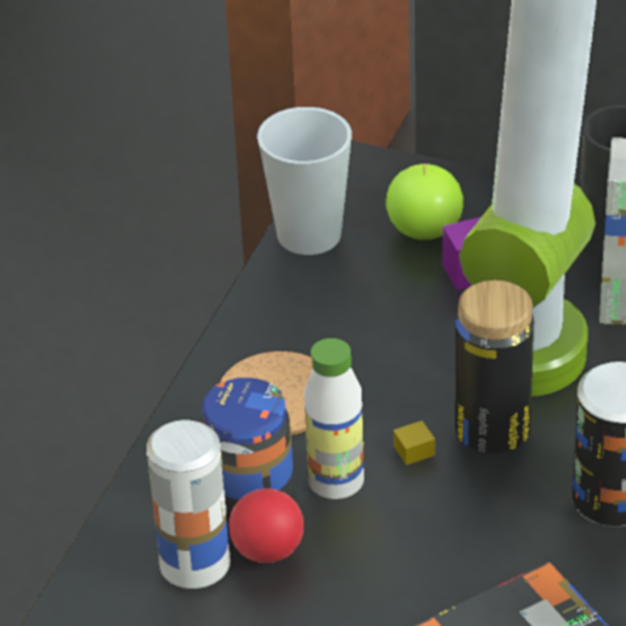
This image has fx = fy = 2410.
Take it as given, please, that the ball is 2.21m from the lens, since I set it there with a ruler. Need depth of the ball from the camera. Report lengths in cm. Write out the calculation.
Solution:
Depth = 221.0 cm (given)
There's nothing to calculate: the depth is 221.0 cm.
